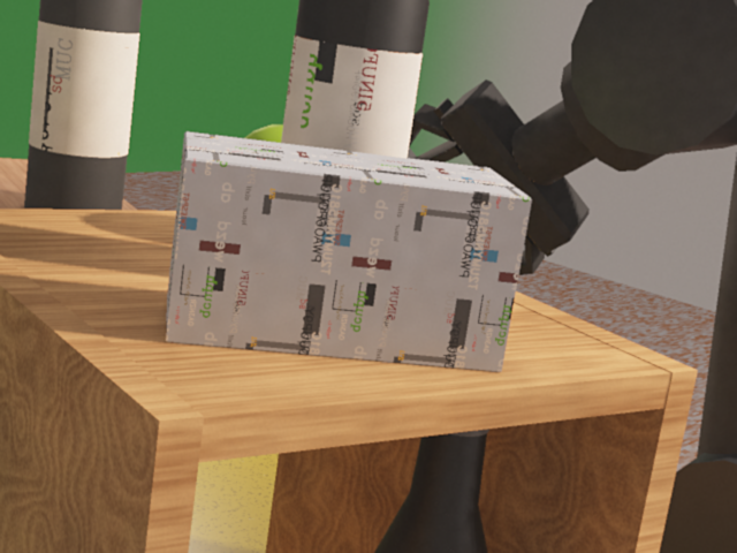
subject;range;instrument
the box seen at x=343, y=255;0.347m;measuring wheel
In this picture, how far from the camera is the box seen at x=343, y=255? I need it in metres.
It's 0.347m, as stated.
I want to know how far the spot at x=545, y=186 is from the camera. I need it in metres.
The depth is 0.614m.
